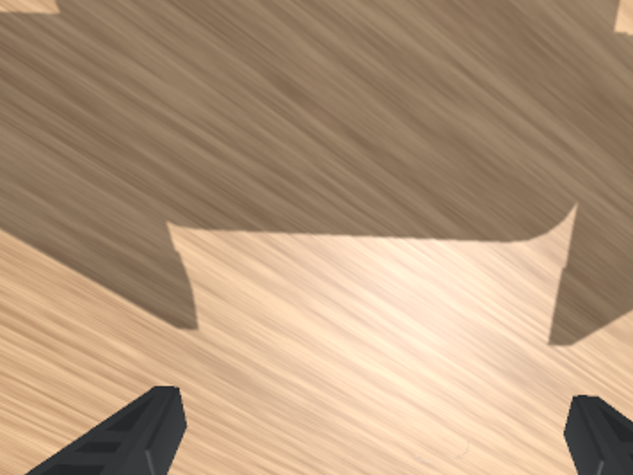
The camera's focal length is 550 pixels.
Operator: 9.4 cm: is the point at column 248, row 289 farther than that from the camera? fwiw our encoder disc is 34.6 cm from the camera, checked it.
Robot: Yes
